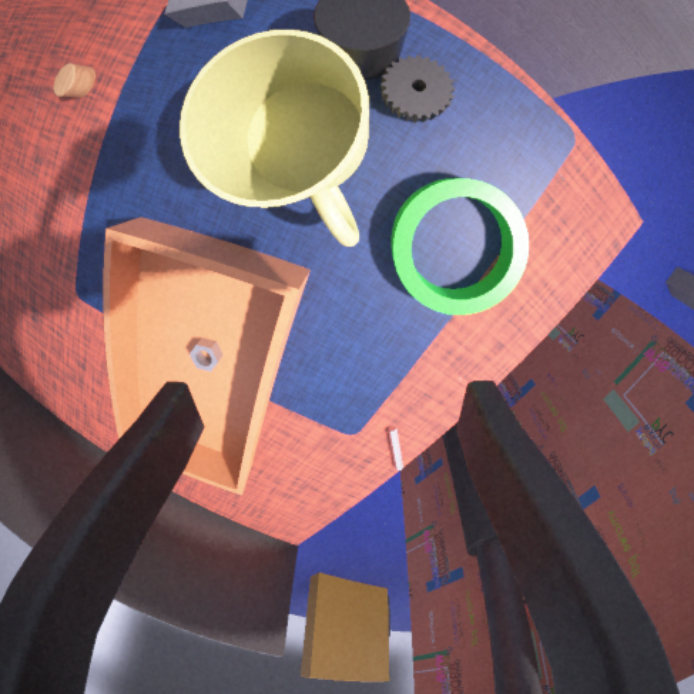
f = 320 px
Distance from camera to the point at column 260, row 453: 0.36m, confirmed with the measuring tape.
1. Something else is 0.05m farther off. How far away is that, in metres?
0.41m.
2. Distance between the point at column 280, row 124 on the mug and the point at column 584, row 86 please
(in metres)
0.72m.
